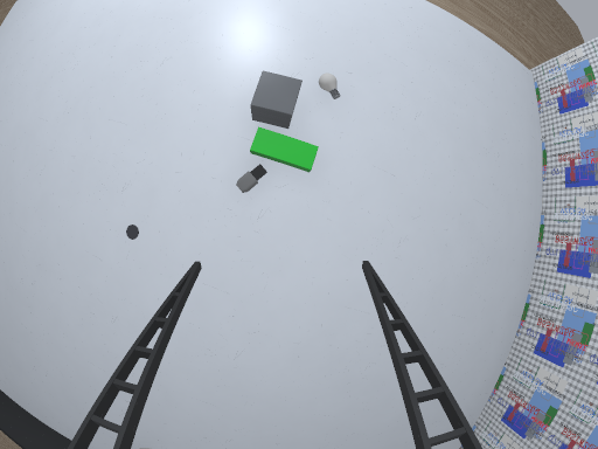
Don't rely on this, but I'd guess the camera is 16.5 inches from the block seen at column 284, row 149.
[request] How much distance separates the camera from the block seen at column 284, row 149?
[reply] About 12.4 inches.
